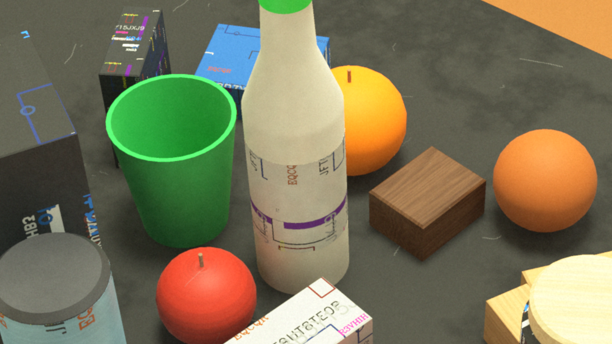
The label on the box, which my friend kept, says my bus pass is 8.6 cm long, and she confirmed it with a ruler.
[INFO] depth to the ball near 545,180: 89 cm
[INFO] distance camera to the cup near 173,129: 95 cm
